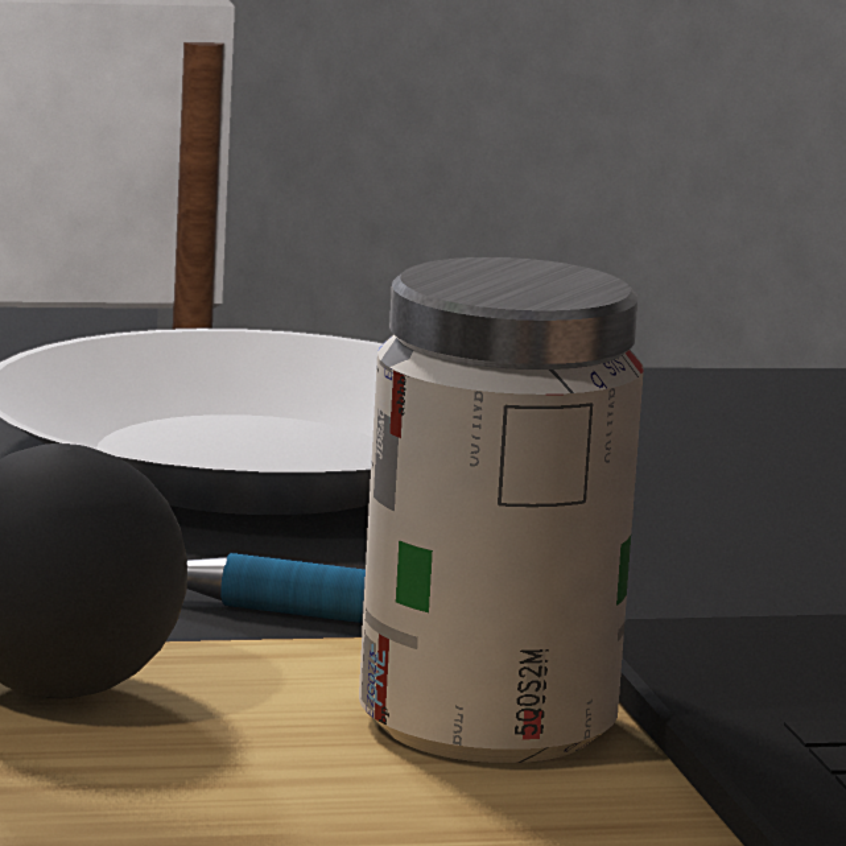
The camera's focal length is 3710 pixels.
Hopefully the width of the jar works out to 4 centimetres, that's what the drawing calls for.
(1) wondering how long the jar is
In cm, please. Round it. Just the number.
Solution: 13
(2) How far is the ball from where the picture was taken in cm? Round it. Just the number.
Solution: 94
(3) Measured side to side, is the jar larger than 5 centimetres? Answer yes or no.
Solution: Yes.
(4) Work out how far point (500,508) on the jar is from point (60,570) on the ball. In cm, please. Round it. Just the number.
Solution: 11
